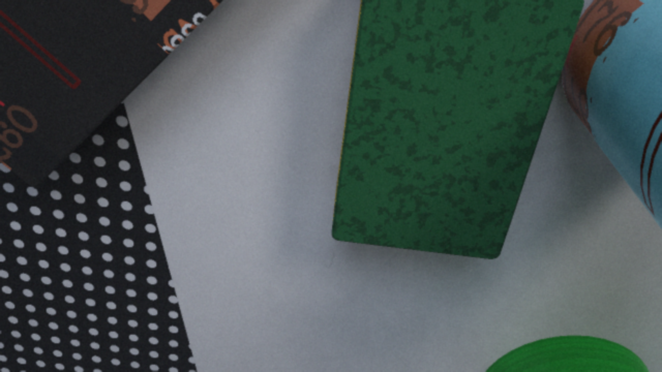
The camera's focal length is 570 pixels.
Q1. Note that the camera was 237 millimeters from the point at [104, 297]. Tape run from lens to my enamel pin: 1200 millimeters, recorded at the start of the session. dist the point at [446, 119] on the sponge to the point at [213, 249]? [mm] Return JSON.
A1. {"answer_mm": 109}

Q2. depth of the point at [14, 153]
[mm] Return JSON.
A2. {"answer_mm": 175}

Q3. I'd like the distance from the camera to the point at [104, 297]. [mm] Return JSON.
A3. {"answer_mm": 237}

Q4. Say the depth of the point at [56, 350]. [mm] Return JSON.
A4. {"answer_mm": 256}

